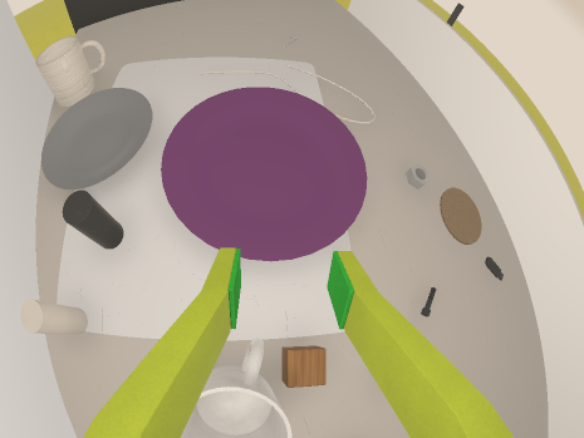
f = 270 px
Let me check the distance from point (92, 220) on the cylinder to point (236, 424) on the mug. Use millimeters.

253 millimetres

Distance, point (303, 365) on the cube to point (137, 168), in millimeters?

308 millimetres

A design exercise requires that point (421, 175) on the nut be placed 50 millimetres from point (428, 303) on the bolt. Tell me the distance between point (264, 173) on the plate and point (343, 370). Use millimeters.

256 millimetres

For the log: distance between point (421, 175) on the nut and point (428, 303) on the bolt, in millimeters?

196 millimetres

